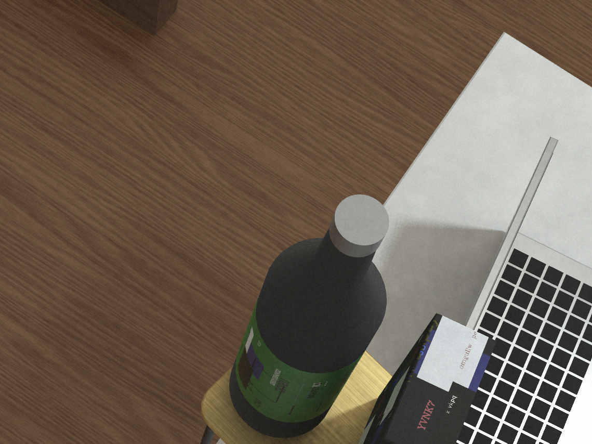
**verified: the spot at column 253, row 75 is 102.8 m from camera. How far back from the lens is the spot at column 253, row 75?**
Roughly 102.8 inches. The 102.8 m figure must have the wrong number or unit.

